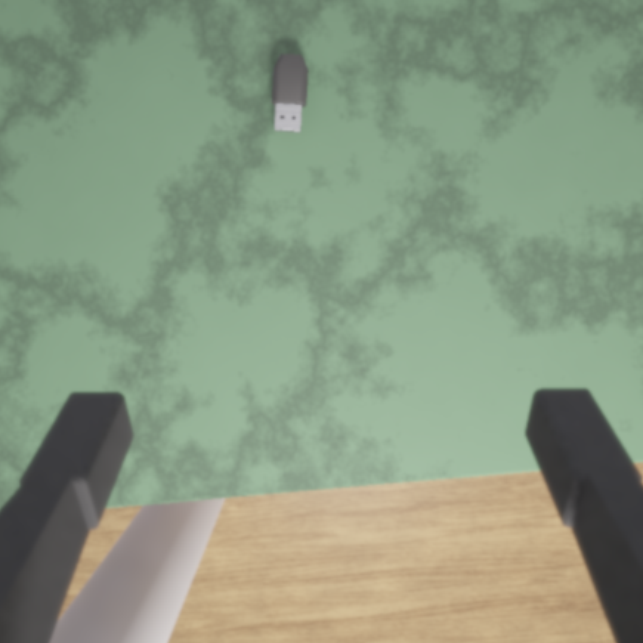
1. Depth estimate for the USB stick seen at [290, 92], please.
26.6 cm
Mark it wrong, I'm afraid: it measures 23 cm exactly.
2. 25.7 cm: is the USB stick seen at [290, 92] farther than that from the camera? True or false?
false
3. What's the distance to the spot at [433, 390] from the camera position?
24.9 cm
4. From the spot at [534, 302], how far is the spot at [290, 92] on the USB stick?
13.2 cm
